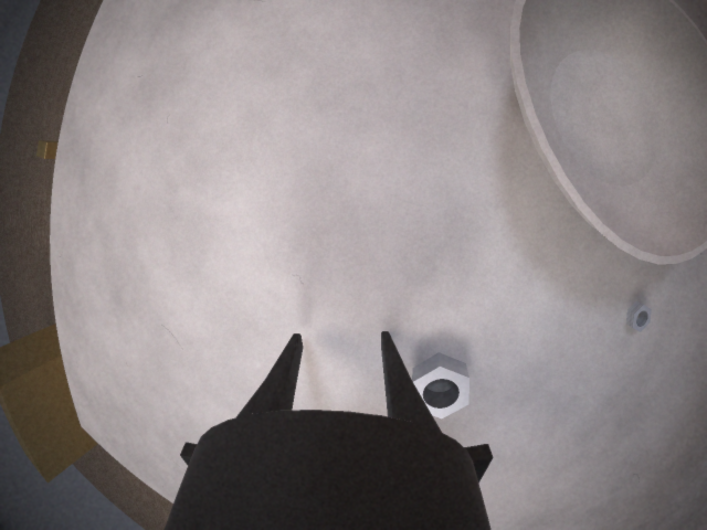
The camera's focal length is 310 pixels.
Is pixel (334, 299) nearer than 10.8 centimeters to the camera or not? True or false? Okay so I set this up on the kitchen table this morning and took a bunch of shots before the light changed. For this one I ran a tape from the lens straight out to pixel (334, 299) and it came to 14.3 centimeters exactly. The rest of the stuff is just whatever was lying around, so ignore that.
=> False
